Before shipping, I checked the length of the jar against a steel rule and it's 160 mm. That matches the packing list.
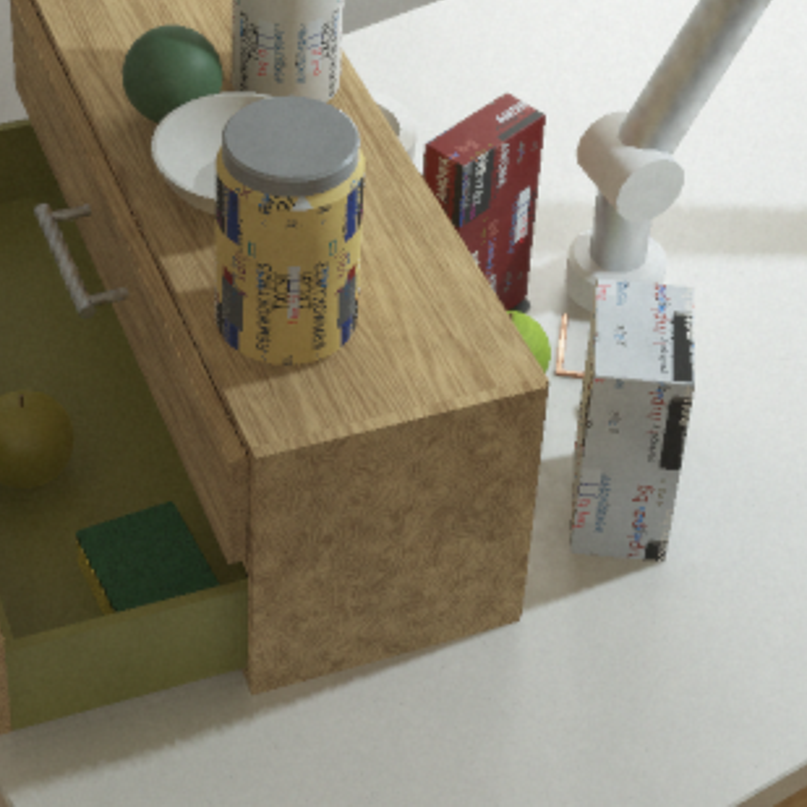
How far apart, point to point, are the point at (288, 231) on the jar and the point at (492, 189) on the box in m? 0.36 m.
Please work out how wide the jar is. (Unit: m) 0.08 m.
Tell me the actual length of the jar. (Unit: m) 0.16 m.
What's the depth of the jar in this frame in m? 1.4 m.
